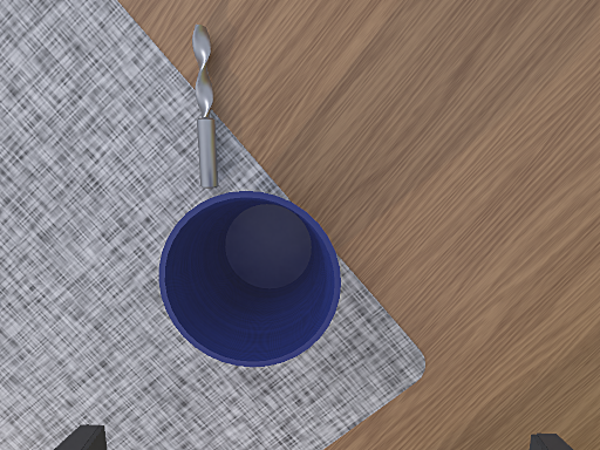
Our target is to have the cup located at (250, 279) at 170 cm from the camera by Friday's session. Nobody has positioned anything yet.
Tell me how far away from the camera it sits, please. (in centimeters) 28.4 cm
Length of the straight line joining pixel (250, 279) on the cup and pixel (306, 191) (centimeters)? 6.8 cm
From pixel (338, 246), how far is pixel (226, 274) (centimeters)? 7.3 cm
